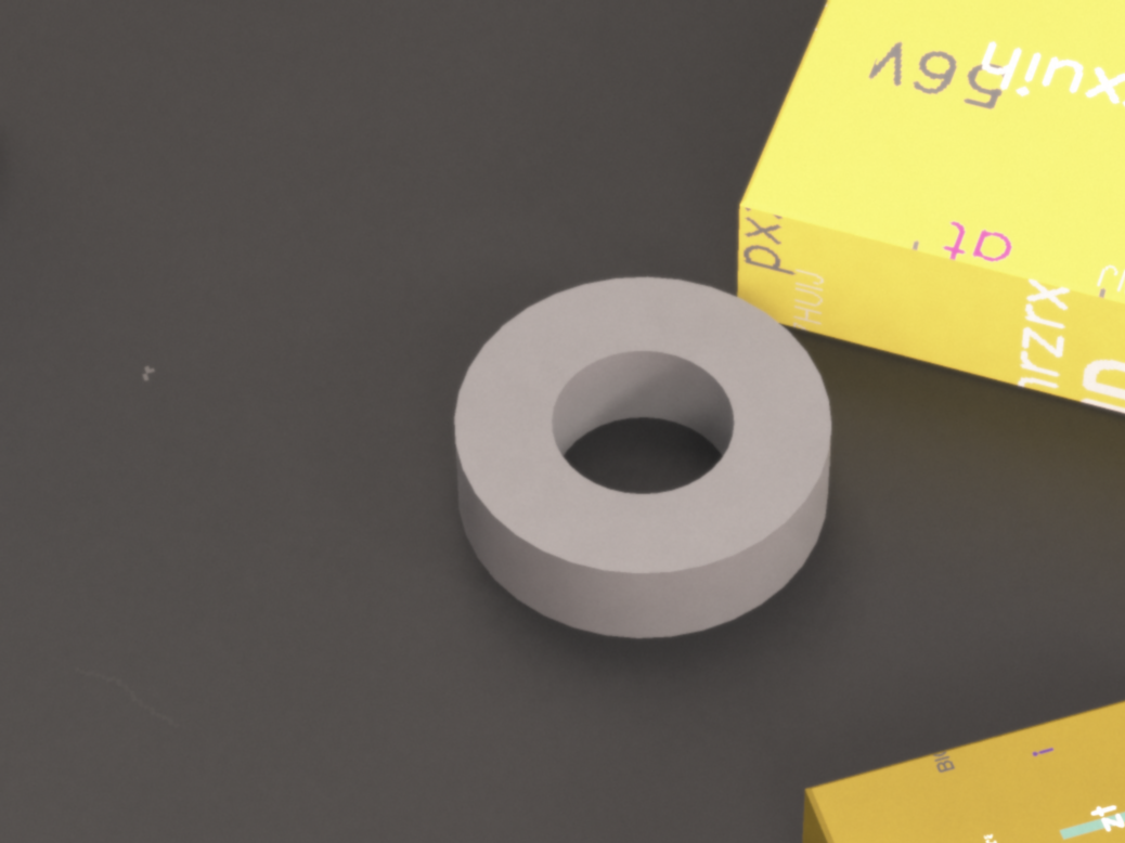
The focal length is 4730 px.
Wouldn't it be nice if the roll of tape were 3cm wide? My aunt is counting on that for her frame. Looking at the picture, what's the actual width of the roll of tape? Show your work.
Depth ≈ 82.4 cm
Edge pixels: (458, 466), (829, 448)
Apparent size = √((829 − 458)² + (466 − 448)²) = 371 px
True size = depth × apparent size ÷ focal length = 82.4 × 371 ÷ 4730 = 6.5 cm
